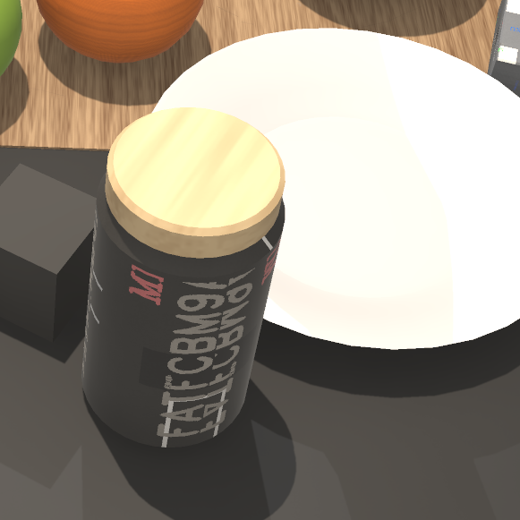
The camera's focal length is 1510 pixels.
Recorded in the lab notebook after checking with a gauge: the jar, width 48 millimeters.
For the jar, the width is 48 millimeters.
